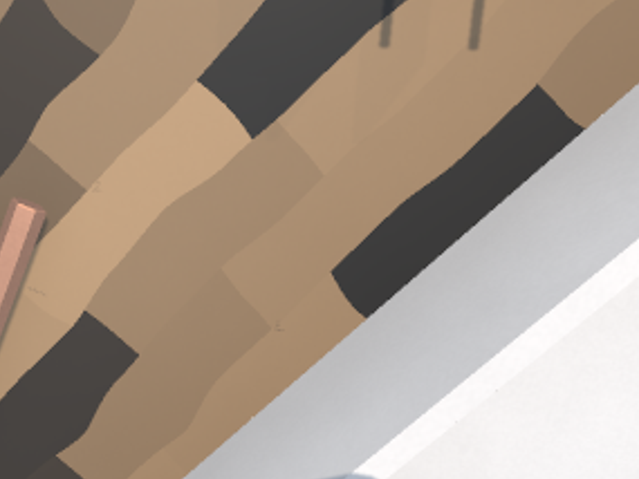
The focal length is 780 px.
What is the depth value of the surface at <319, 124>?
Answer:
12.1 centimeters
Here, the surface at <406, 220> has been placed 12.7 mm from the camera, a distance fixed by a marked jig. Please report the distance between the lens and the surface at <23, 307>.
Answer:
11.8 centimeters
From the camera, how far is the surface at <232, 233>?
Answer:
12.2 centimeters
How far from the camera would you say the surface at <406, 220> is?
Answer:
Roughly 12.7 centimeters. The 12.7 mm figure must have the wrong number or unit.
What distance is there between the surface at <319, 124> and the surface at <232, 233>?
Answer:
2.1 centimeters
